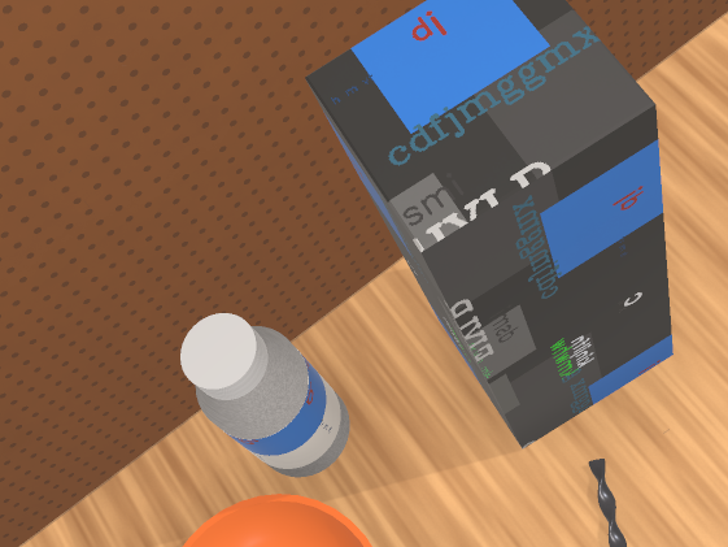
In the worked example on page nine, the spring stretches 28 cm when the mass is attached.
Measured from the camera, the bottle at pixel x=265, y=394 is 44 cm away.
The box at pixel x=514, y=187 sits 31.4 cm from the camera.
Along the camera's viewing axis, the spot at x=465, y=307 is 35.5 cm out.
